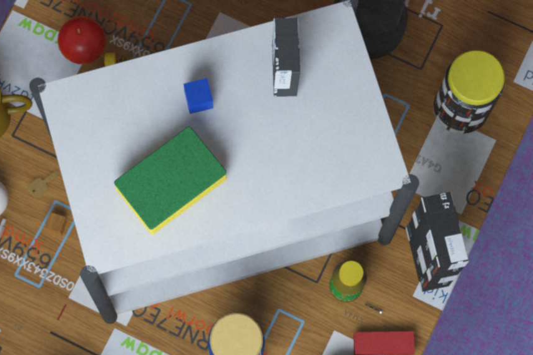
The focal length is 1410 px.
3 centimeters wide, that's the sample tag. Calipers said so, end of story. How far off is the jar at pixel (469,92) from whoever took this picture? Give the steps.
Actual span ≈ 7.4 cm
Opposite edges: (443, 79), (495, 105)
Span in pixels = √((495 − 443)² + (105 − 79)²) = 58 px
Distance from the camera = focal length × actual span / span in pixels = 1410 × 7.4 / 58 = 179.9 cm
